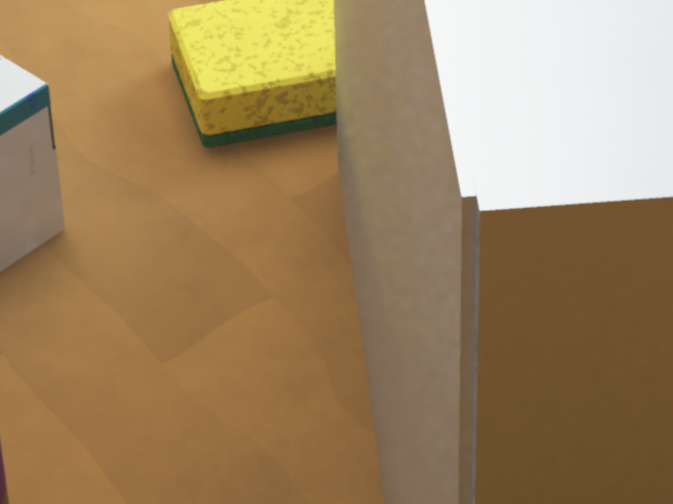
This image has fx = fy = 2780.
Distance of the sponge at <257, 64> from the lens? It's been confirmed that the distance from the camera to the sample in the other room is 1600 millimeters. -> Depth: 1179 millimeters.
